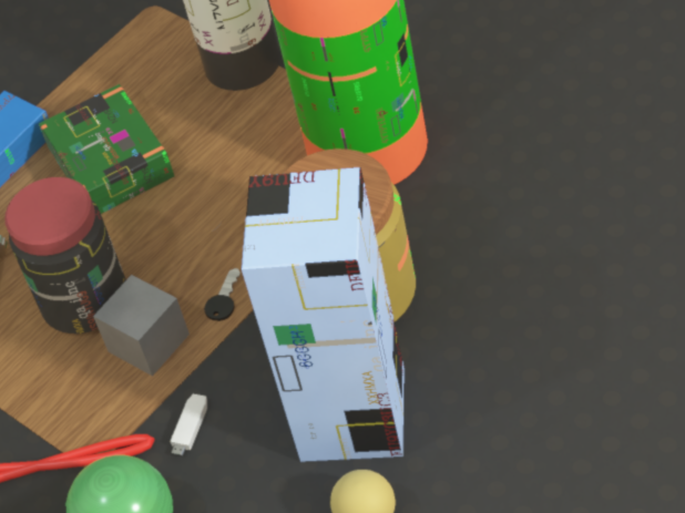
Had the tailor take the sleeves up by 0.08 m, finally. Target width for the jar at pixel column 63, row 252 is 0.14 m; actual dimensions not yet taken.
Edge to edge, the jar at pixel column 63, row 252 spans 0.06 m.
